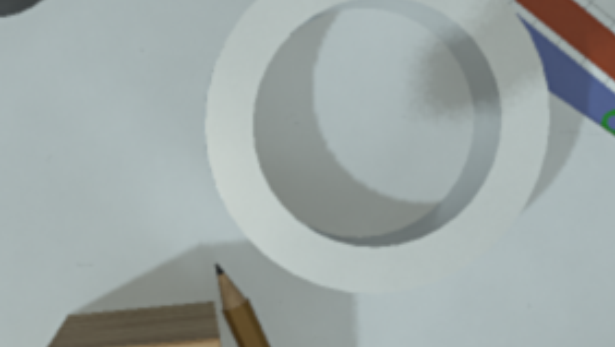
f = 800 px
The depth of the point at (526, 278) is 288 millimetres.
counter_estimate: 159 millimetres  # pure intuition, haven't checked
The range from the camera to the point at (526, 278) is 288 millimetres.
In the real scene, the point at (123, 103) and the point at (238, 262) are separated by 66 millimetres, point to point.
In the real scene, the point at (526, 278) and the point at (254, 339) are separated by 96 millimetres, point to point.
